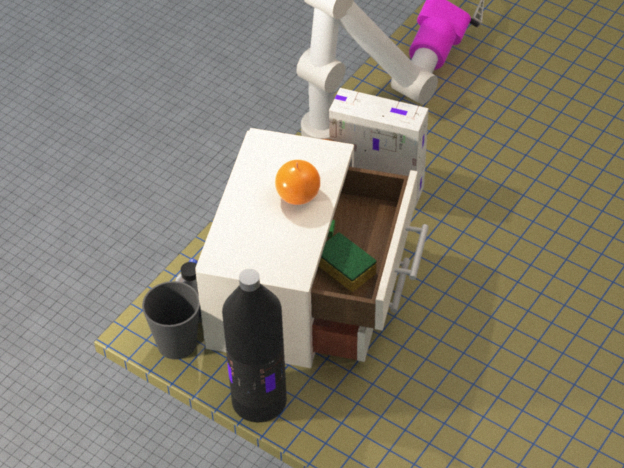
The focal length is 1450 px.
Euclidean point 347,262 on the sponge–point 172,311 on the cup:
0.3 m.
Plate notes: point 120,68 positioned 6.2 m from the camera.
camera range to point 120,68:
6.2 m.
